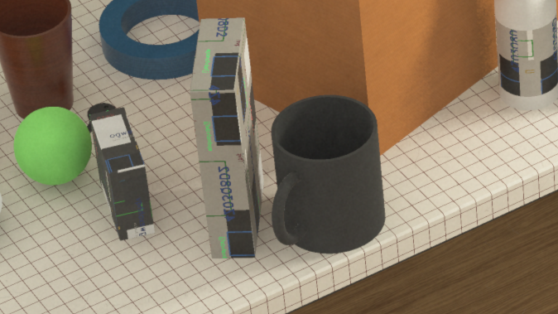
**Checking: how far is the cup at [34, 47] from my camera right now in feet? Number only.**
9.3

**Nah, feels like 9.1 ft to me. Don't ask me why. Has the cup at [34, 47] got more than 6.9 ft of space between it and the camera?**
Yes.

